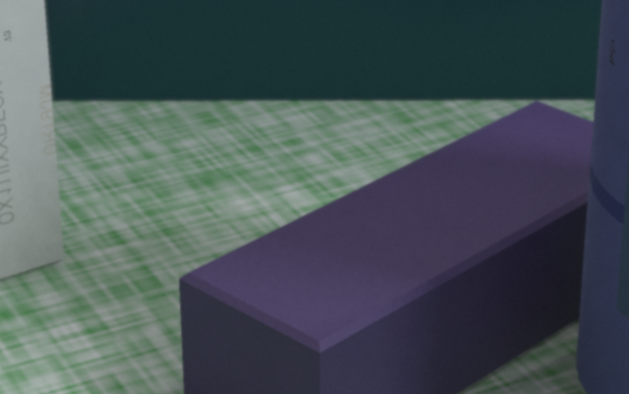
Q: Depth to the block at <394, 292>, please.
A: Roughly 11.6 inches.
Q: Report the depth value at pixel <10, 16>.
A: Roughly 12.9 inches.
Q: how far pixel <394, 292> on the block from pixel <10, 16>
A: Roughly 3.4 inches.
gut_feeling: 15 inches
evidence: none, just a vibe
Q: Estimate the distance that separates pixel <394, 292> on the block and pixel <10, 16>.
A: Roughly 3.4 inches.
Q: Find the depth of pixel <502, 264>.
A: Roughly 12.3 inches.
